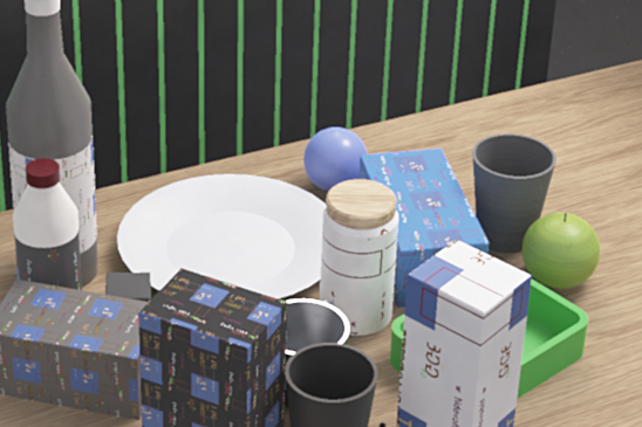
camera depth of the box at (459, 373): 1.33 m
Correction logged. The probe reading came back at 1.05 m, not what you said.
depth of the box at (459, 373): 1.05 m
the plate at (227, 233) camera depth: 1.35 m
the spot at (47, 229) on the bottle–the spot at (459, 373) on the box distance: 0.32 m
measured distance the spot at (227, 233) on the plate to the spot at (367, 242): 0.18 m
